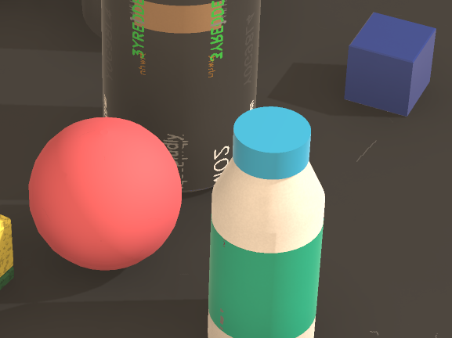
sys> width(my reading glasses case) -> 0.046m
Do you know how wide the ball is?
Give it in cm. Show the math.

Distance from the camera ≈ 79.4 cm
Opposite edges: (29, 194), (181, 194)
Size in pixels = 181 − 29 = 152 px
Focal length ≈ 1850 px
Real size = distance from the camera × size in pixels ÷ focal length = 79.4 × 152 ÷ 1850 = 6.5 cm
